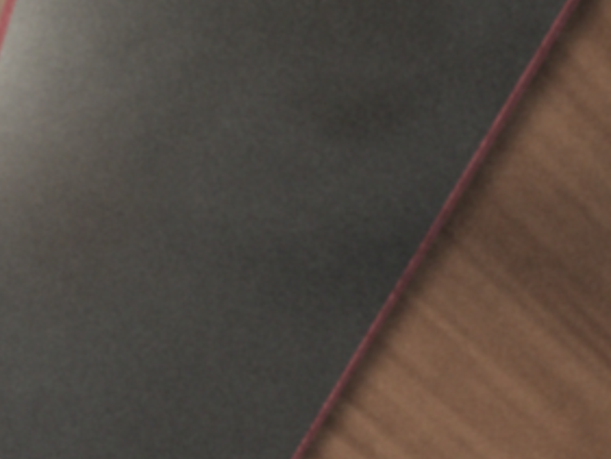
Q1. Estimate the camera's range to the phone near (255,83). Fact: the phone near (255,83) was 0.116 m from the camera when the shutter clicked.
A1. 0.116 m.

